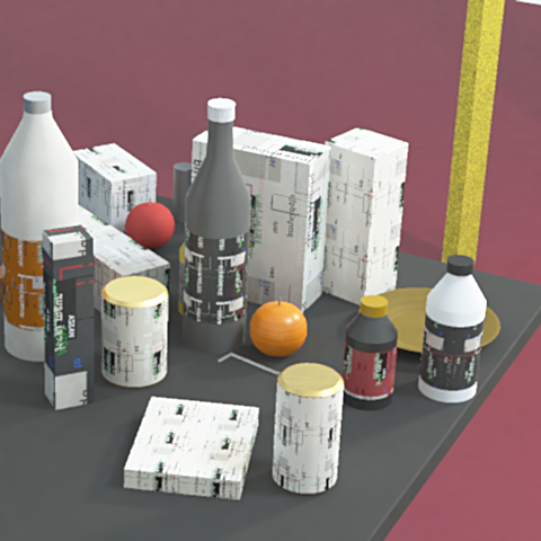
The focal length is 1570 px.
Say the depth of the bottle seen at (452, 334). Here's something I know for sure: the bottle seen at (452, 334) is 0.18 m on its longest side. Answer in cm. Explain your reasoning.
Actual span = 18.0 cm, as given
Edges: (445, 401), (461, 255)
Span in the image = √((461 − 445)² + (401 − 255)²) = 147 px
Distance from the camera = focal length × actual span / span in the image = 1570 × 18.0 / 147 = 192.2 cm
